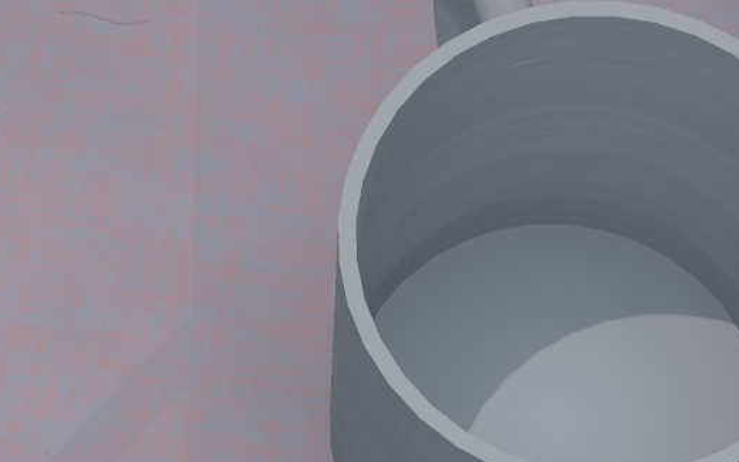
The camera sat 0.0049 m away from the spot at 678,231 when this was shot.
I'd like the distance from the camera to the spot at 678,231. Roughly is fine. I think there's been a mix-up: it looks like 0.61 m, not 0.0049 m.
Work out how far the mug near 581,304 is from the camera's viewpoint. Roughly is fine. 0.62 m.
